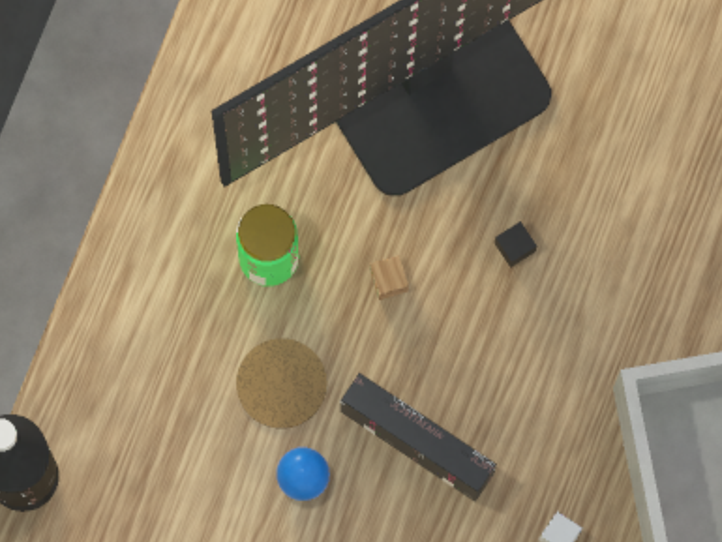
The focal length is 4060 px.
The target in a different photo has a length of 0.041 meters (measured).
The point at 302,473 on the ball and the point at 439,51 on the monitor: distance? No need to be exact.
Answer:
The straight-line distance between the point at 302,473 on the ball and the point at 439,51 on the monitor is 0.5 meters.
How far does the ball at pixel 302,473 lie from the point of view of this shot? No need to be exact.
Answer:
The distance from the camera to the ball at pixel 302,473 is 4.3 meters.
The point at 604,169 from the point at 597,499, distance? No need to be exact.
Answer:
The vector from the point at 604,169 to the point at 597,499 has a length of 0.4 meters.
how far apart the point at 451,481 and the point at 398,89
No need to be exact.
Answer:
From the point at 451,481 to the point at 398,89 it is 0.4 meters.
